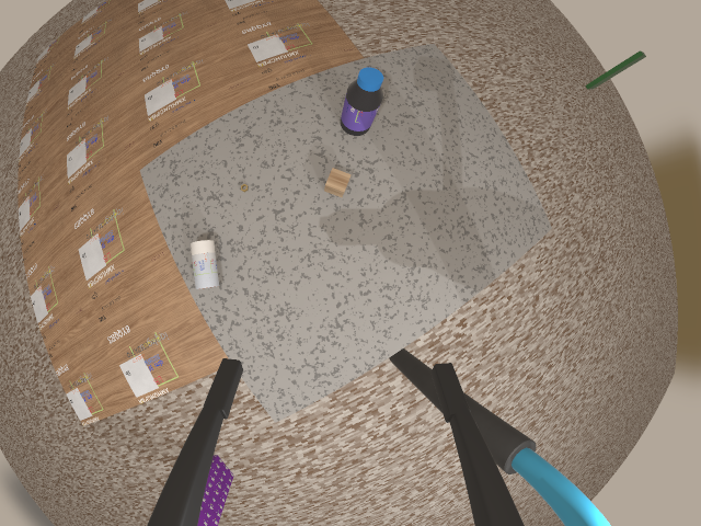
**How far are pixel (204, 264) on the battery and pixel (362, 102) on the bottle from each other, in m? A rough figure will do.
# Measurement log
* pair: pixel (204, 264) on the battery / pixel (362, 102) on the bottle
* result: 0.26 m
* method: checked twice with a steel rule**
0.26 m

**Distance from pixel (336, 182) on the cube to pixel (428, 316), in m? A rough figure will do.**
0.21 m

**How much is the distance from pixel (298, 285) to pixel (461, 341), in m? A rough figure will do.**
1.11 m

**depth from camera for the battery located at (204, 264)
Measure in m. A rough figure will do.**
0.29 m

